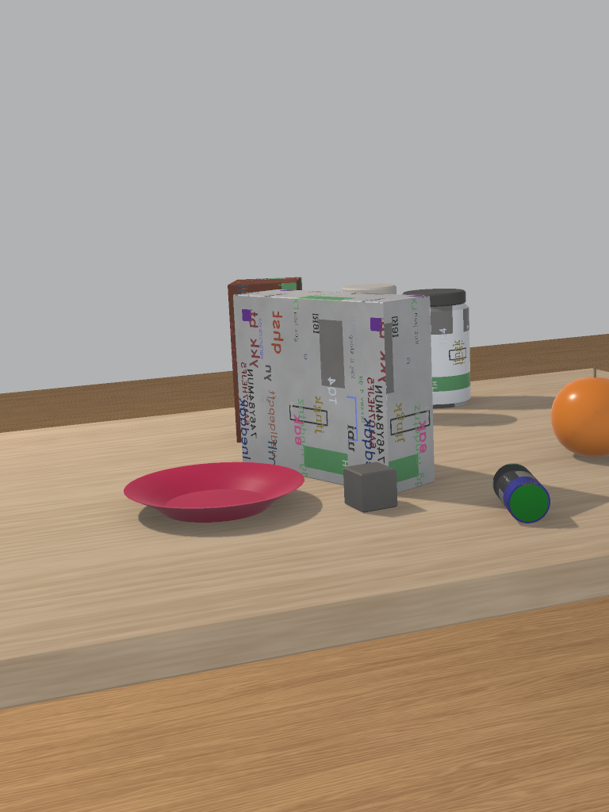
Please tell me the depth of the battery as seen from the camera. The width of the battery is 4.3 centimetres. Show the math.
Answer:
Real size = 4.3 cm (given)
Endpoints: (506, 506), (535, 479)
Size in pixels = √((535 − 506)² + (506 − 479)²) = 40 px
Focal length ≈ 1110 px
Depth = focal length × real size / size in pixels = 1110 × 4.3 / 40 = 119.3 cm
